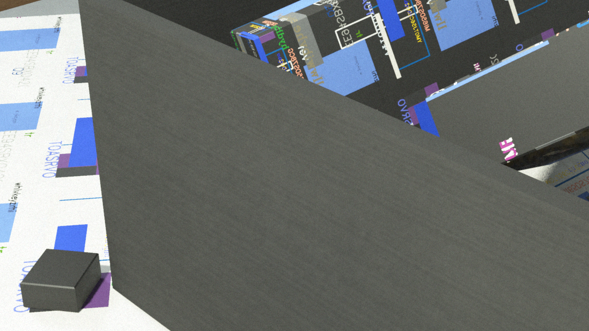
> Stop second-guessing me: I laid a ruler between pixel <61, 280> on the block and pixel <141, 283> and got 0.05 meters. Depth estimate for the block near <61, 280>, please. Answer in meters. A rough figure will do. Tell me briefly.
The depth of the block near <61, 280> is 0.68 meters.
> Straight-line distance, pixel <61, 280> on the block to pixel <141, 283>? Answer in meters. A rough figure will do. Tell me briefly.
Measured in 3D, the distance from pixel <61, 280> on the block to pixel <141, 283> is 0.05 meters.
